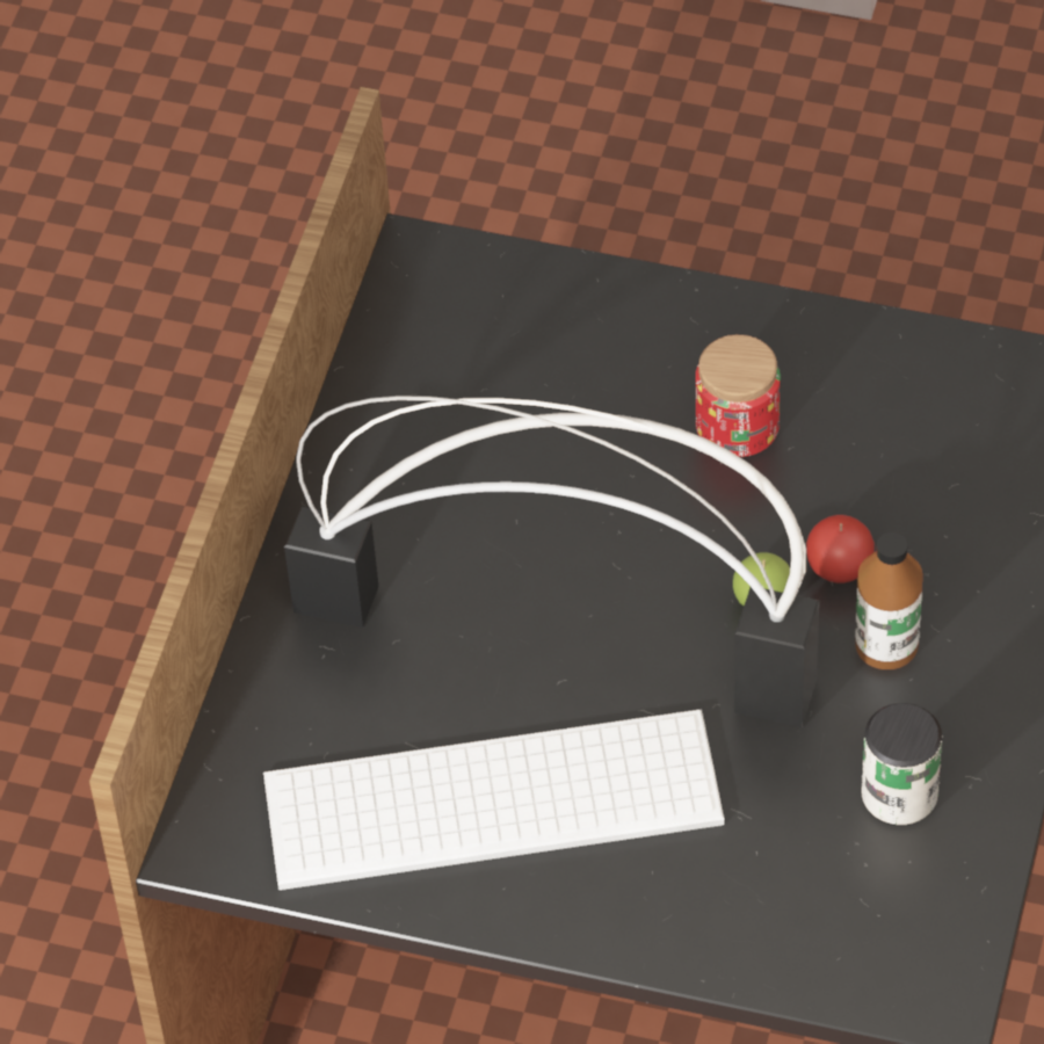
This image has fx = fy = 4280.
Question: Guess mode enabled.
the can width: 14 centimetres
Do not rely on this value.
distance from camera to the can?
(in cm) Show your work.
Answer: Physical size ~ 7.2 cm
Edges: (863, 761), (938, 765)
Size in pixels = sqrt((938 - 863)**2 + (765 - 761)**2) = 75 px
Distance from the camera = focal length * physical size / size in pixels = 4280 * 7.2 / 75 = 410.9 cm
